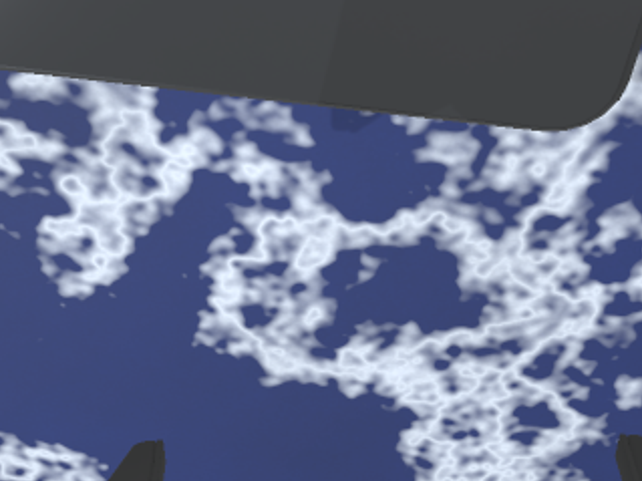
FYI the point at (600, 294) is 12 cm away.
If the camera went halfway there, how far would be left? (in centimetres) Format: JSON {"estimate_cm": 6}
